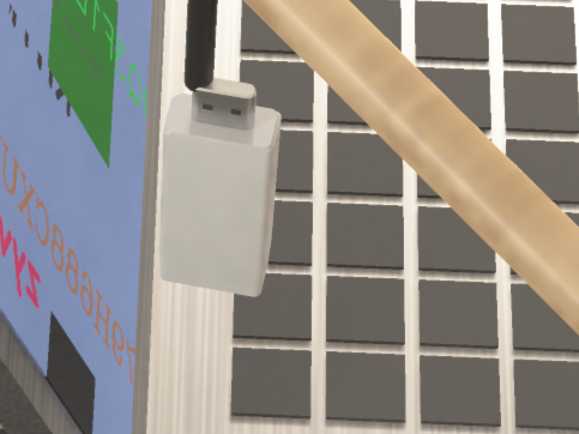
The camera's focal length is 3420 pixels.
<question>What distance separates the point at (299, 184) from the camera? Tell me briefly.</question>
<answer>The depth of the point at (299, 184) is 720 millimetres.</answer>
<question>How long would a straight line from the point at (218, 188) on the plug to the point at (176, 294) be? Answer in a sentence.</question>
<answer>The vector from the point at (218, 188) on the plug to the point at (176, 294) has a length of 256 millimetres.</answer>
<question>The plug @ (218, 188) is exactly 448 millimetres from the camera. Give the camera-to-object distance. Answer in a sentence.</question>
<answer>The plug @ (218, 188) has a depth from the camera of 448 millimetres.</answer>
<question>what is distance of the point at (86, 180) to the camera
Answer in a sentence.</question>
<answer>Along the camera's viewing axis, the point at (86, 180) is 673 millimetres out.</answer>
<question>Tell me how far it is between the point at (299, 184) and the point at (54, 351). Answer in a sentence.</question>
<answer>Taking depth into account, the point at (299, 184) and the point at (54, 351) are 101 millimetres apart.</answer>
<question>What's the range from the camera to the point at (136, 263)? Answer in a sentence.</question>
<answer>The z-distance from the camera to the point at (136, 263) is 694 millimetres.</answer>
